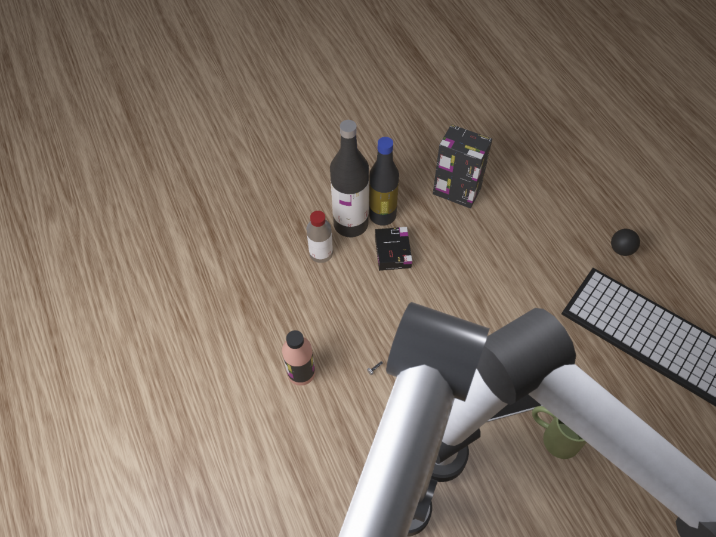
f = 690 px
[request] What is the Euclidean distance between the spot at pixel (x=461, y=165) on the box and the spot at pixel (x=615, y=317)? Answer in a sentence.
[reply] Measured in 3D, the distance from the spot at pixel (x=461, y=165) on the box to the spot at pixel (x=615, y=317) is 42.9 cm.
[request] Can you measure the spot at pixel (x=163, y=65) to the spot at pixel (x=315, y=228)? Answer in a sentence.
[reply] A string stretched from the spot at pixel (x=163, y=65) to the spot at pixel (x=315, y=228) would measure 72.7 cm.
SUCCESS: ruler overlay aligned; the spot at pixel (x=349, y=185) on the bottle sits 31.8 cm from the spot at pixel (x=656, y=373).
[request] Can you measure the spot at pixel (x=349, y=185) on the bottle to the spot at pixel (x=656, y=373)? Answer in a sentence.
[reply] Going straight from the spot at pixel (x=349, y=185) on the bottle to the spot at pixel (x=656, y=373) covers 31.8 cm.
